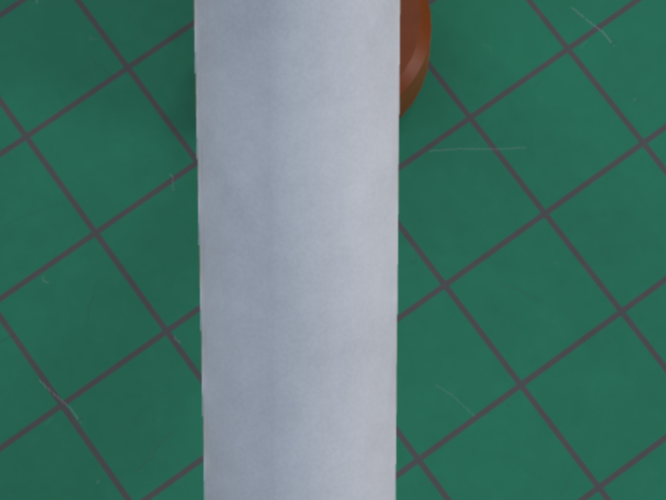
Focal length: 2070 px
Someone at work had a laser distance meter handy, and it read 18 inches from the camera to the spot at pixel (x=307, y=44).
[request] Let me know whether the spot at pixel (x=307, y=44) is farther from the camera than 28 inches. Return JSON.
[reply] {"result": false}
